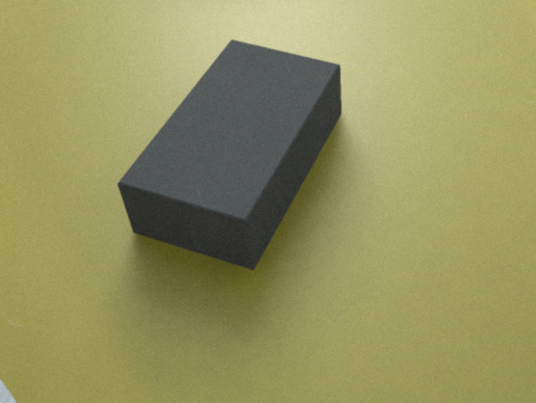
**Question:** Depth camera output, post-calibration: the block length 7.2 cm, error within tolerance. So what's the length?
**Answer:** 7.2 cm

